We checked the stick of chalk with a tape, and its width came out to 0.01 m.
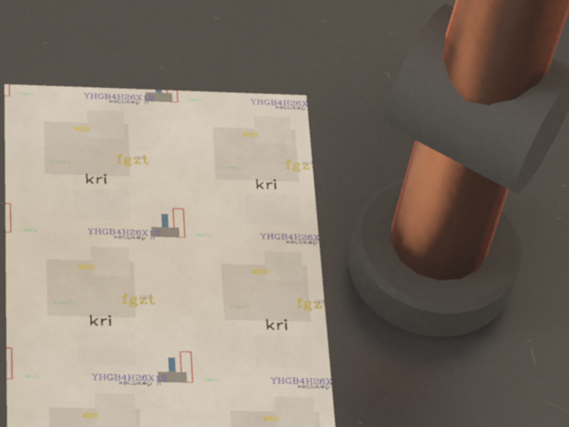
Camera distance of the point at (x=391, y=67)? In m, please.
2.02

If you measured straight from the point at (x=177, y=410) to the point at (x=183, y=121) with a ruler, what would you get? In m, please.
0.24

